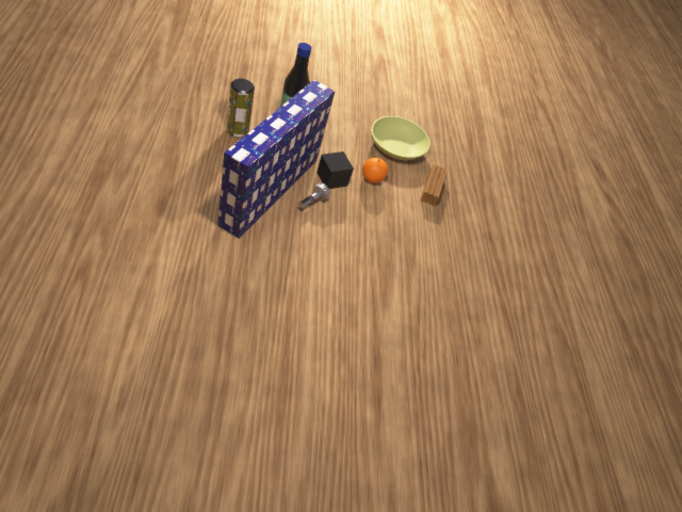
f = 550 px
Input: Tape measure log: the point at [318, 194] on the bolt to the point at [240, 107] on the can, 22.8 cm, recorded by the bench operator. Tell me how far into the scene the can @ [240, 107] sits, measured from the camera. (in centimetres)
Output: 106 cm from the camera.
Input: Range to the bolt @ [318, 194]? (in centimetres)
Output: Depth: 104.6 cm.
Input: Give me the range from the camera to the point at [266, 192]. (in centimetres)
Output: The depth is 96.6 cm.
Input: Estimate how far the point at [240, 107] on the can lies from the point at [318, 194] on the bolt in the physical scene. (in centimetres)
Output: Straight line: 22.8 cm.
